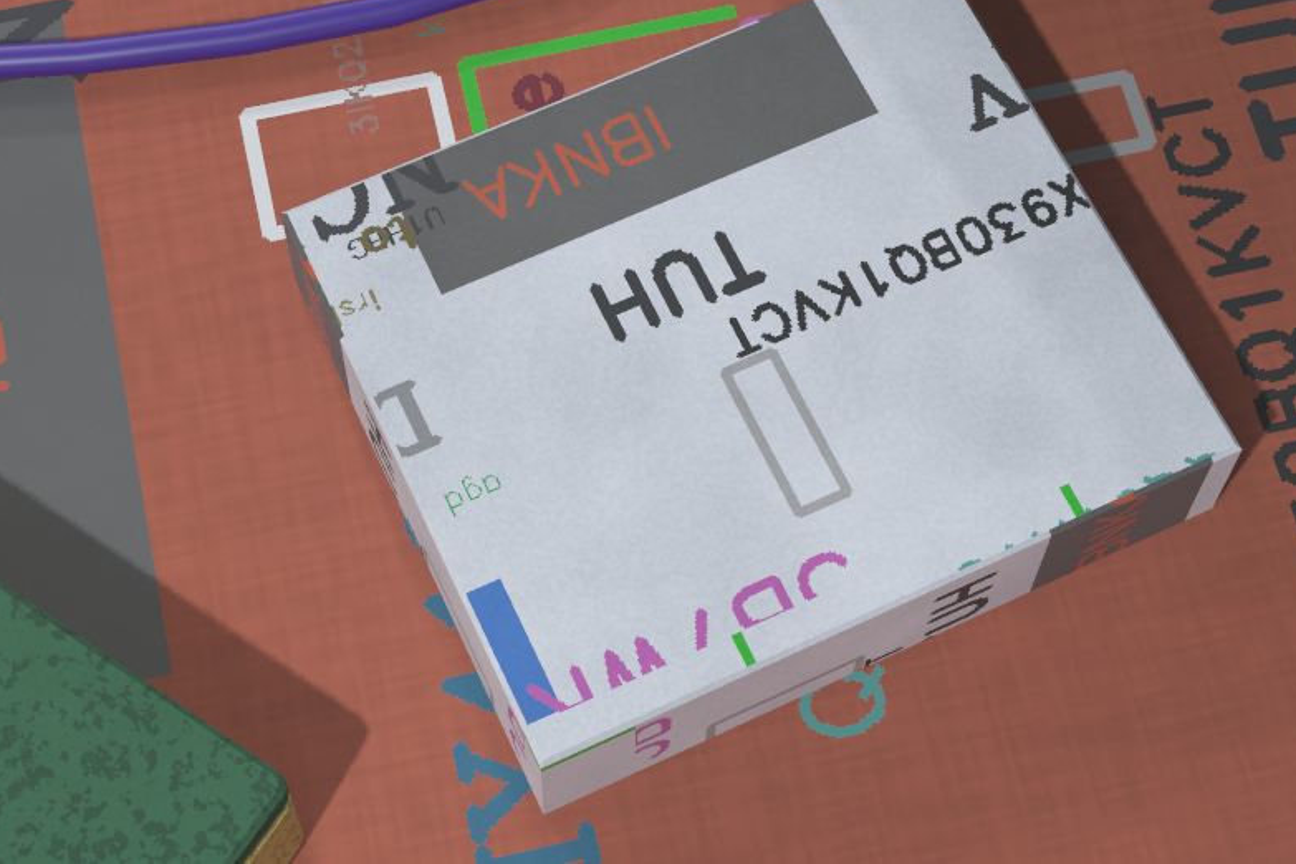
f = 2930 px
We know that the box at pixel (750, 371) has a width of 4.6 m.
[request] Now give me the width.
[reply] I think there's been a mix-up: it looks like 4.6 inches, not 4.6 m.
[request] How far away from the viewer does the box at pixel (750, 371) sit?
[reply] 17.3 inches
